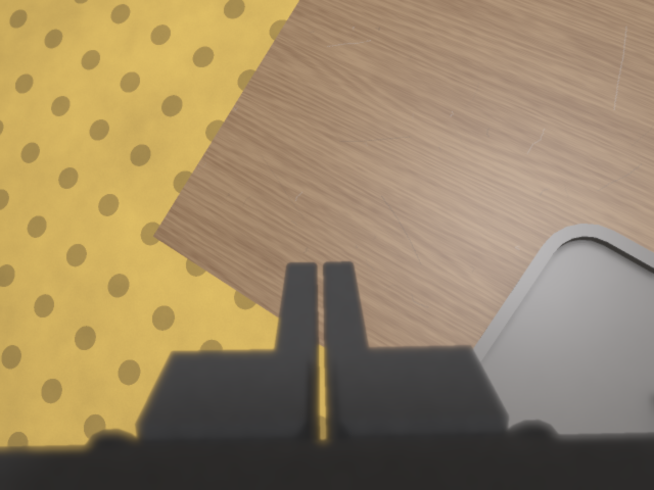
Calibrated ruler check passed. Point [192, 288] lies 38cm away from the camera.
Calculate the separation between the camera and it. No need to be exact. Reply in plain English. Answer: Measured from the camera, point [192, 288] is 38cm away.
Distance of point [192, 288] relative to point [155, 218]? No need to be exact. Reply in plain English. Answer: The straight-line distance between point [155, 218] and point [192, 288] is 6cm.
